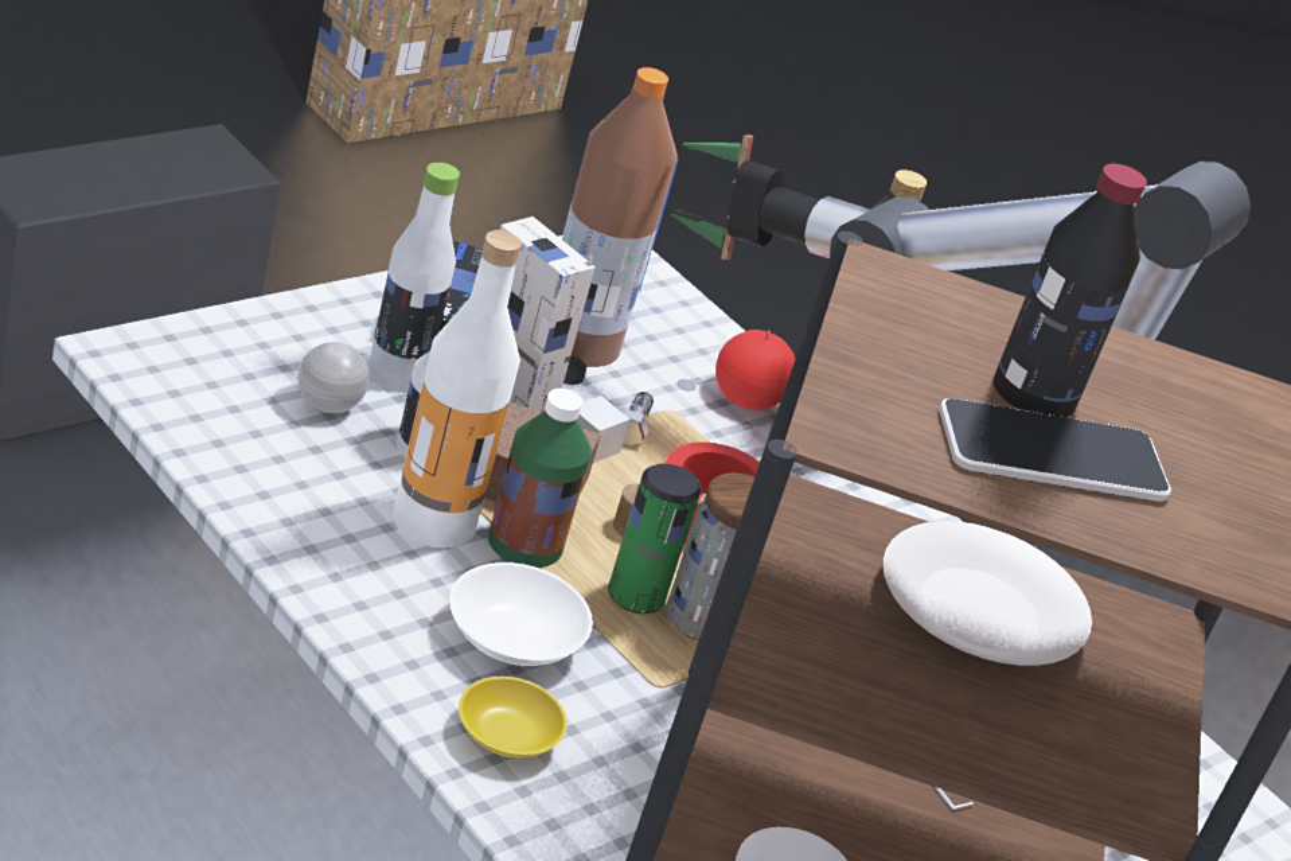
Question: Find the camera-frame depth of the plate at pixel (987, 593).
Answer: 1.82 m

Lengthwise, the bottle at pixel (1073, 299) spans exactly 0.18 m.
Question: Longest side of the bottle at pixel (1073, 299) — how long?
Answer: 0.18 m

